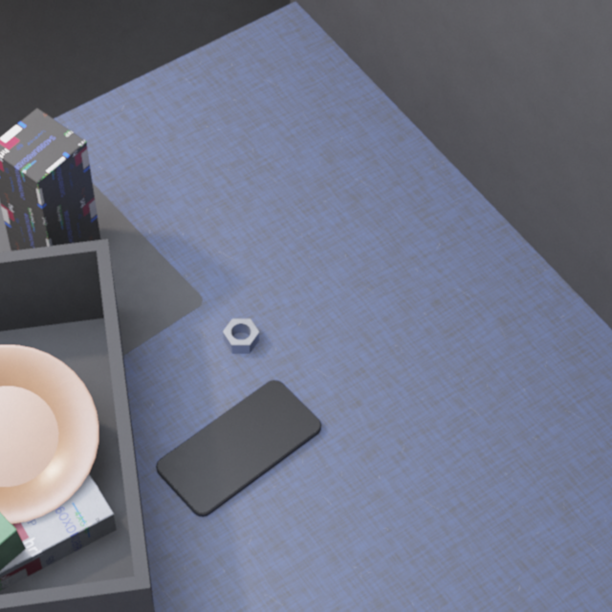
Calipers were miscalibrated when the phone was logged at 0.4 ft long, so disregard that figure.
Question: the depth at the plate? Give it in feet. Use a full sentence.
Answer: In camera coordinates, the plate has a depth of 5.1 ft.

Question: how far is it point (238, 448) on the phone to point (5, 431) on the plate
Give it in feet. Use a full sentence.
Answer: The Euclidean distance from point (238, 448) on the phone to point (5, 431) on the plate measures 0.7 ft.

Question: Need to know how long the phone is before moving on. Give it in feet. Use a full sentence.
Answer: The overall length of the phone works out to 0.5 ft.

